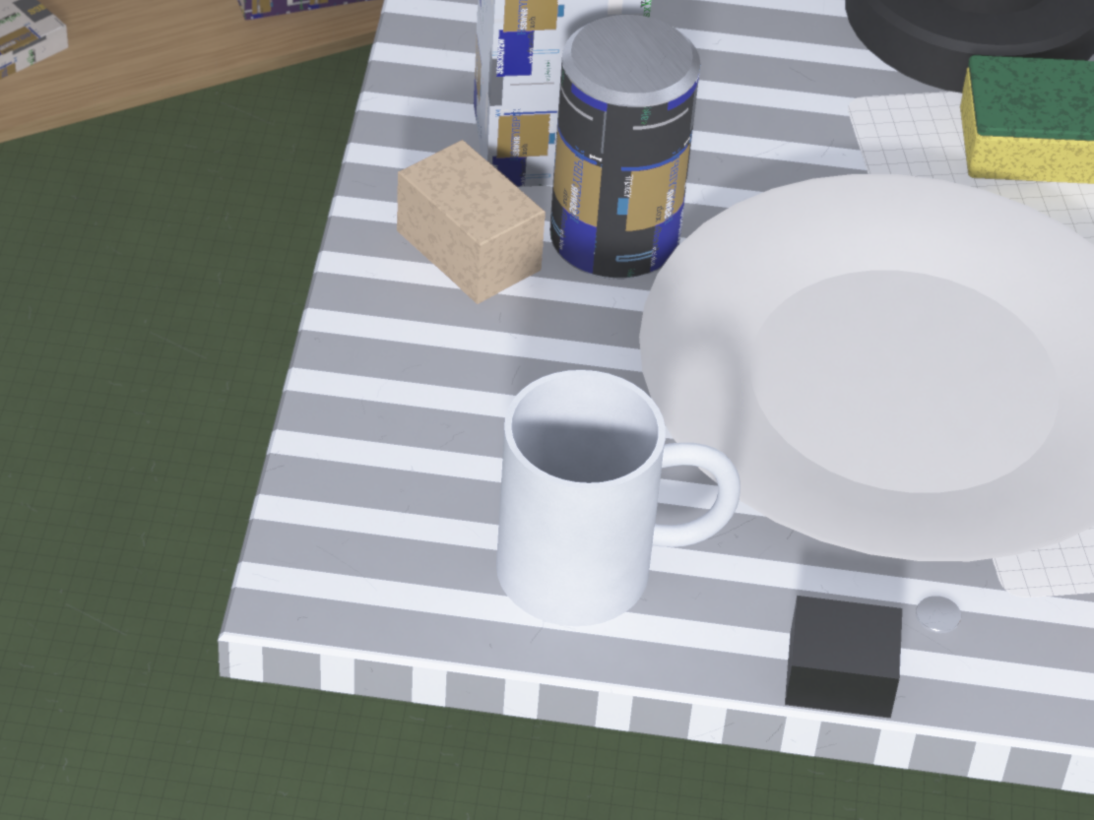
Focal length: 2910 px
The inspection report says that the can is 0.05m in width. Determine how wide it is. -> 0.05m
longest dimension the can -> 0.1m
